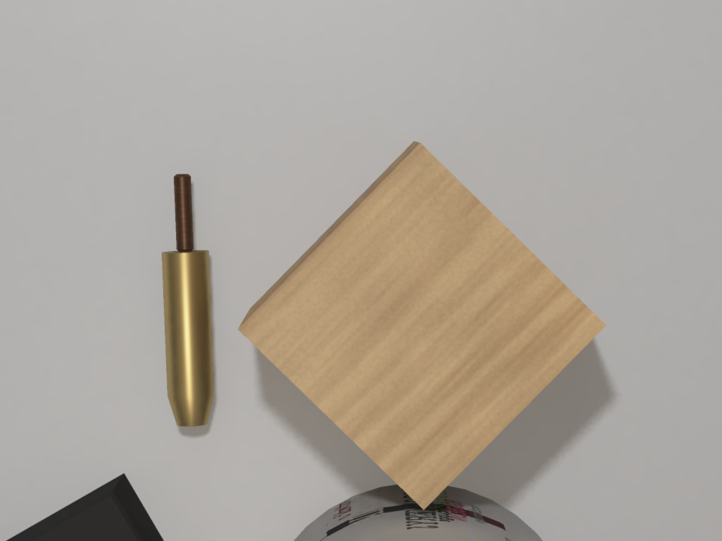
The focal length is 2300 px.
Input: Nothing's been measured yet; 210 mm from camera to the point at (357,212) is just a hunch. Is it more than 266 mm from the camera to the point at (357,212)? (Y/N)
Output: Y
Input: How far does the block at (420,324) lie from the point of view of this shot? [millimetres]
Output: 484 mm
